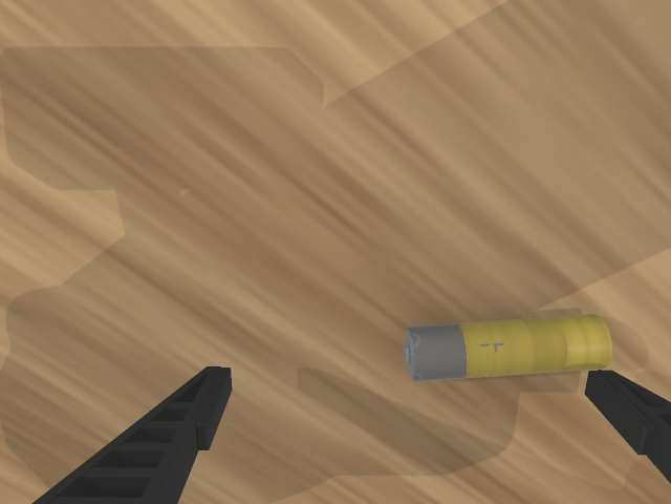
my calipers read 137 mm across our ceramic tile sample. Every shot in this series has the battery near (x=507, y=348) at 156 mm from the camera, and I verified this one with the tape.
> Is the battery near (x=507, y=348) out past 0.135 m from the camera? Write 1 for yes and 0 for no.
1
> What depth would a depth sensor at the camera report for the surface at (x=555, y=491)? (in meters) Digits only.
0.198
